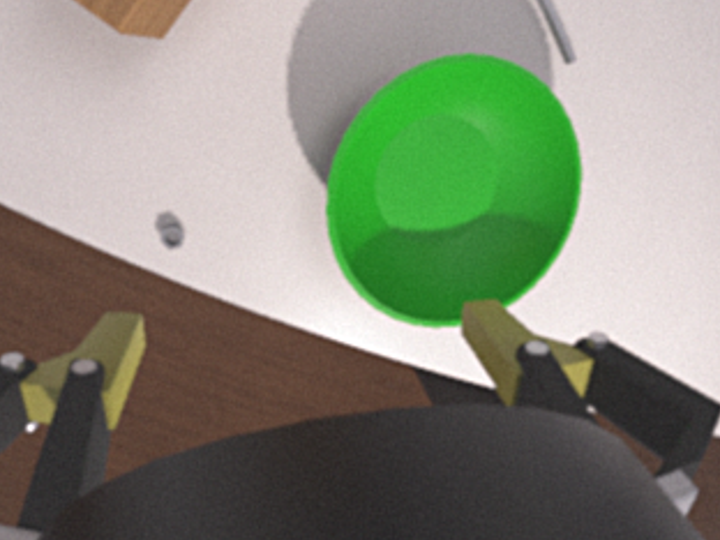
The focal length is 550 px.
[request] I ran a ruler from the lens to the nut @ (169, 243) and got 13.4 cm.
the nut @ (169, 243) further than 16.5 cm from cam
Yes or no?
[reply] no
